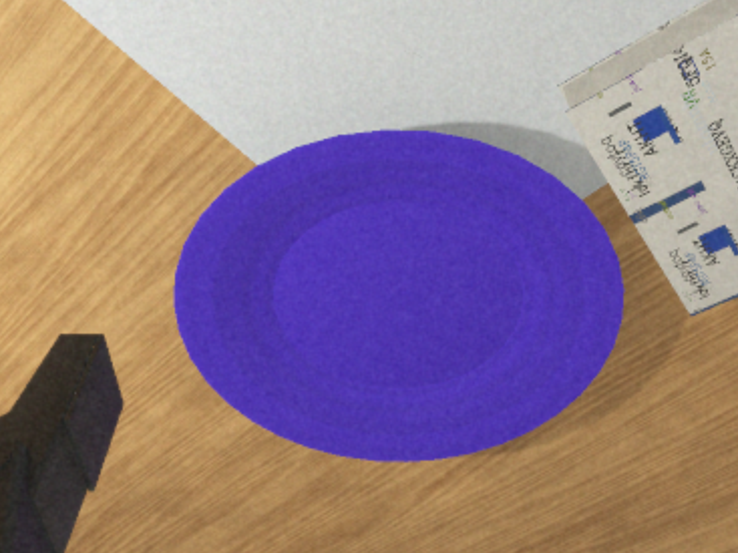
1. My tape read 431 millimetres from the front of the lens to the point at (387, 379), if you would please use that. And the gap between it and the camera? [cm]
43.1 cm
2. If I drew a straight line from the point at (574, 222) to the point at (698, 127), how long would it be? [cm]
6.3 cm
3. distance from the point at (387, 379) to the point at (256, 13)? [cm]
20.1 cm
